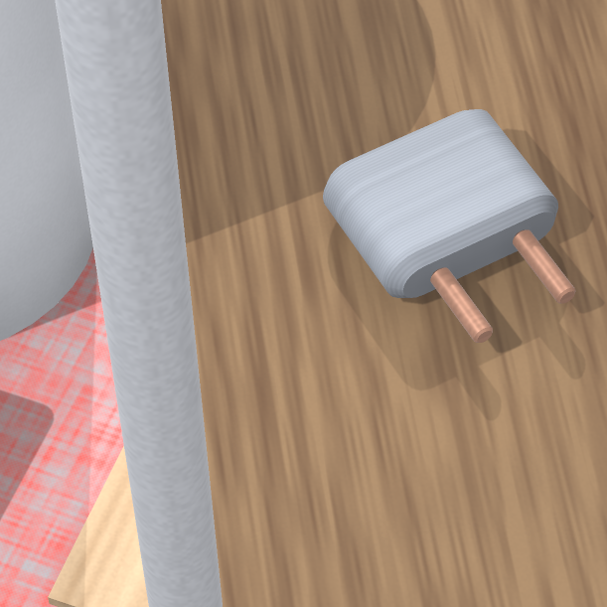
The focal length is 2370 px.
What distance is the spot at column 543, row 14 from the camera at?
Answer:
Maybe 517 millimetres.
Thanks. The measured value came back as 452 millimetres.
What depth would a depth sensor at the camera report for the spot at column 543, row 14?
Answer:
No need to estimate: it's 452 millimetres.
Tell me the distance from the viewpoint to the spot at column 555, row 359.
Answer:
The camera is 405 millimetres from the spot at column 555, row 359.
